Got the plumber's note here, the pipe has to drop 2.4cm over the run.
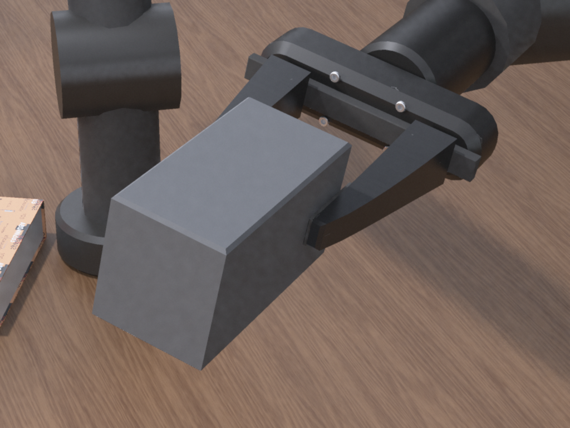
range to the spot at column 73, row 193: 123.6cm.
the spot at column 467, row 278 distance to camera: 119.7cm.
